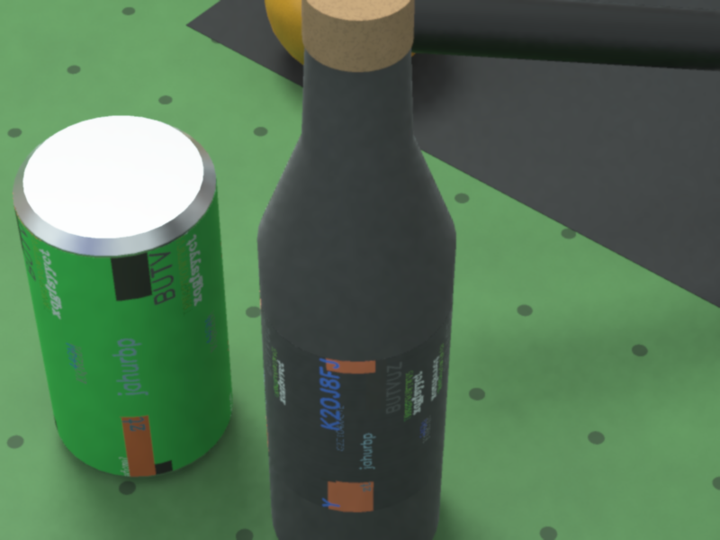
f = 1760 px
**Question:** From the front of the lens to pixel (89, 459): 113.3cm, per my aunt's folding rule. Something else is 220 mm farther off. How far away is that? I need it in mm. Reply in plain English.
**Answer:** Going by the figure you gave, it's 1353 mm.

